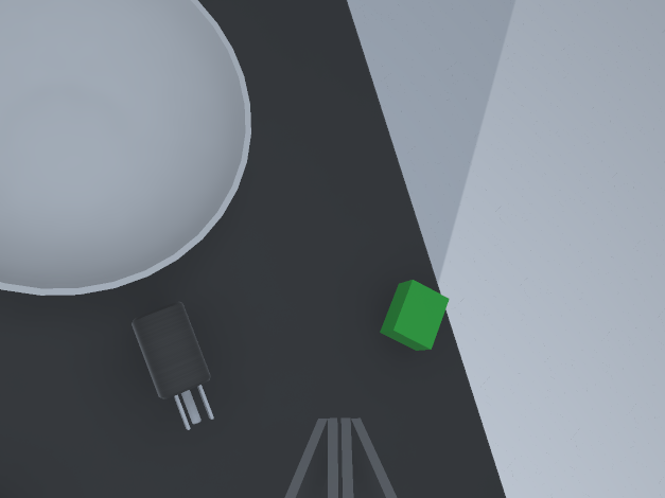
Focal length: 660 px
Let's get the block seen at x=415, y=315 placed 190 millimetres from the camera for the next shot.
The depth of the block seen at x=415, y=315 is 392 millimetres.
